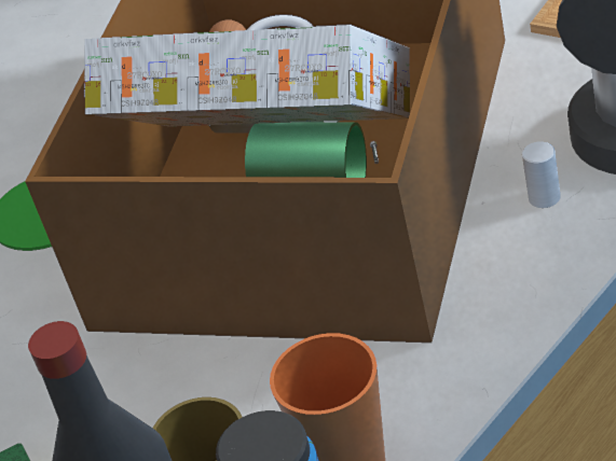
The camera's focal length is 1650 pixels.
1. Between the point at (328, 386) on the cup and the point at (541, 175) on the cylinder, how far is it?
Roughly 11.4 in
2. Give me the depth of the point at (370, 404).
Roughly 45.4 in
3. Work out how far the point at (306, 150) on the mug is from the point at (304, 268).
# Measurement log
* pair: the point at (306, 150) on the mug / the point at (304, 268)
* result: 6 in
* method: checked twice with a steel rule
6 in
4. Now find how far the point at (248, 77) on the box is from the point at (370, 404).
Roughly 11.7 in
